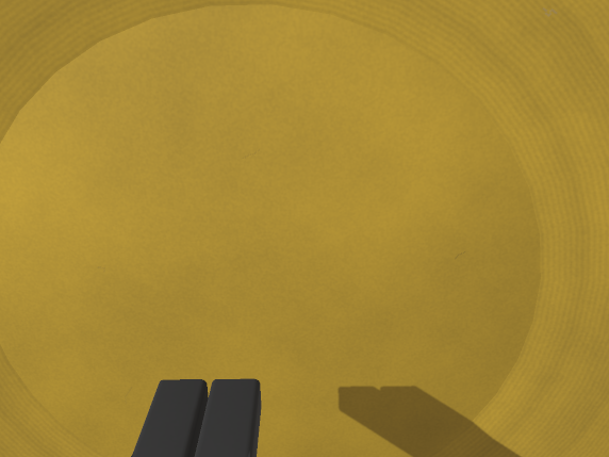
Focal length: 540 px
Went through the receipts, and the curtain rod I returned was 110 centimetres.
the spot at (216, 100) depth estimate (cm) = 12
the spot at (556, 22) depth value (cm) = 10
